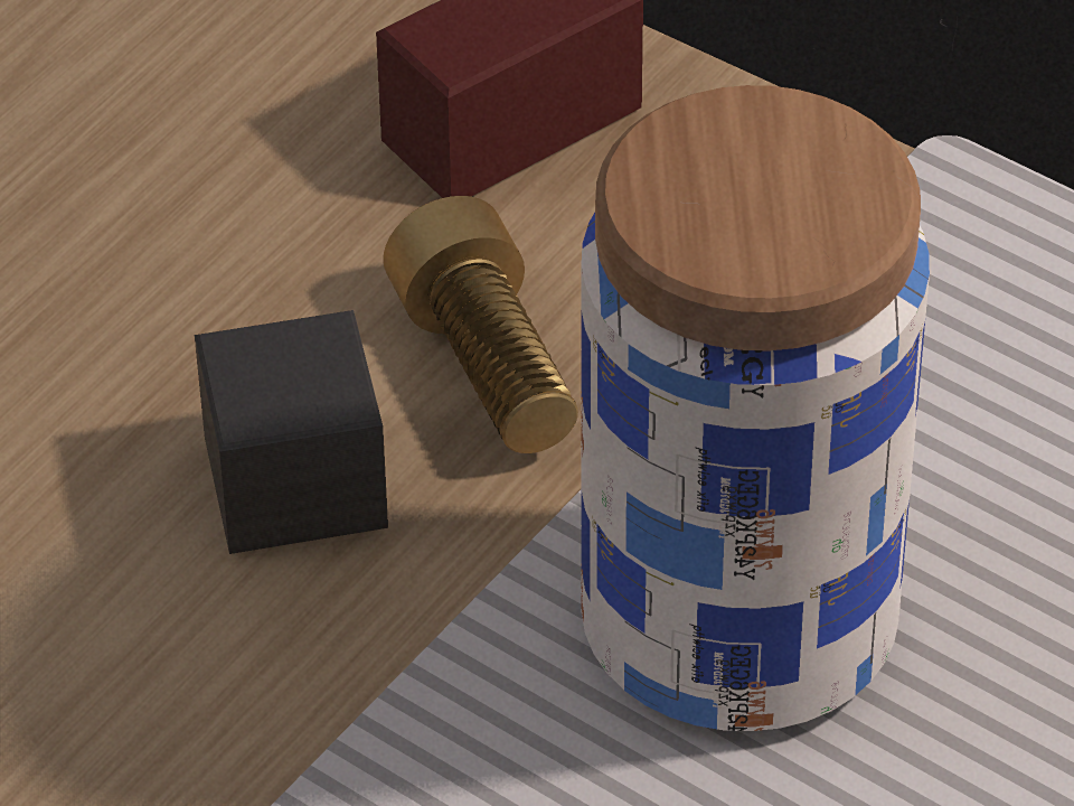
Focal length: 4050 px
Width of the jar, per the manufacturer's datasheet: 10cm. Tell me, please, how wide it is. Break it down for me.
Actual size: about 10.0 cm (as stated)
Answer: 10.0 cm
